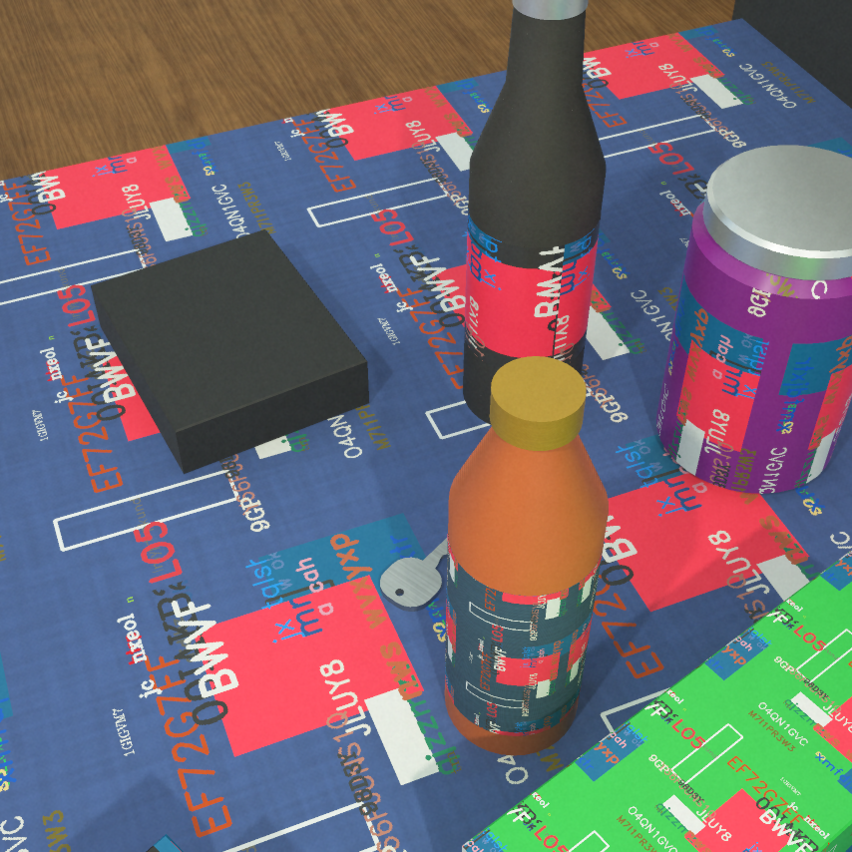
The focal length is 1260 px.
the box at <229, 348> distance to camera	632 mm.
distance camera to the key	563 mm.
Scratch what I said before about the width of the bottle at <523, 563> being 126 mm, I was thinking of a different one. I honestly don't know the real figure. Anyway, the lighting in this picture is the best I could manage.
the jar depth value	518 mm.
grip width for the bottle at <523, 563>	53 mm.
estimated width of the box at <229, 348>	106 mm.
